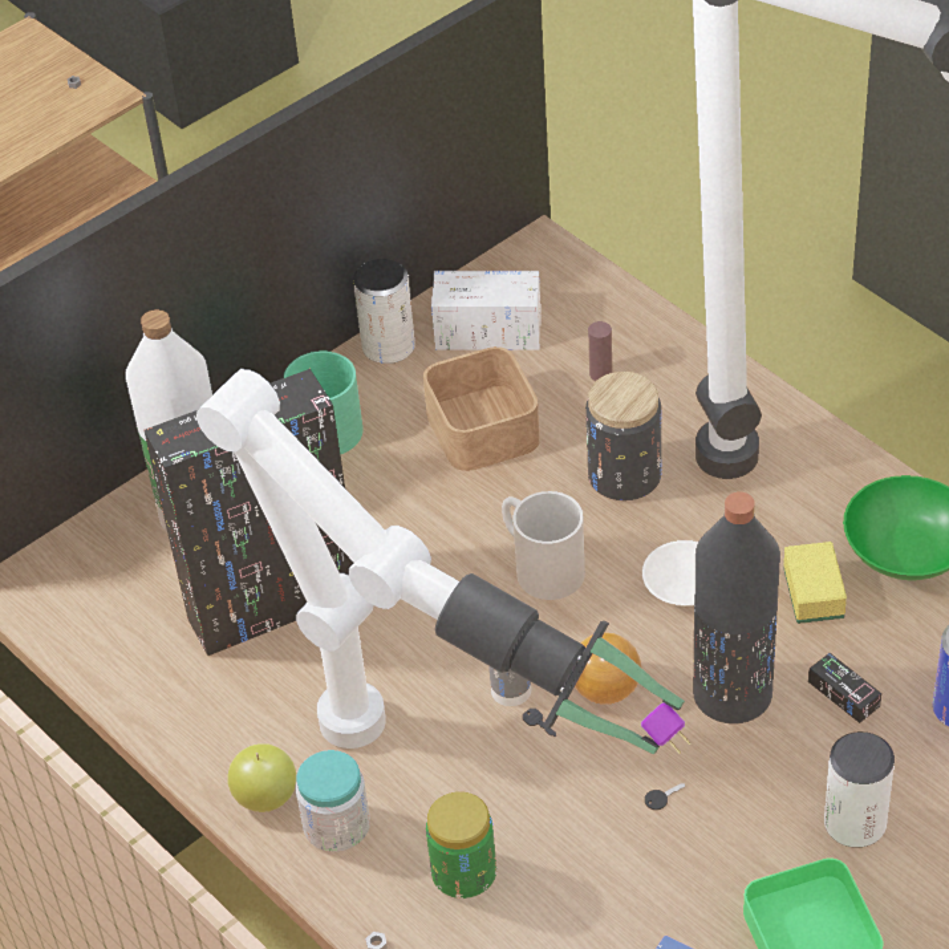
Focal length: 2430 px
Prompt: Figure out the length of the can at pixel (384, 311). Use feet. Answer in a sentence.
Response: It comes to about 0.4ft.

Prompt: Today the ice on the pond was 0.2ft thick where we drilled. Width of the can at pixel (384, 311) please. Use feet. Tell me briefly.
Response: Probably around 0.2ft.

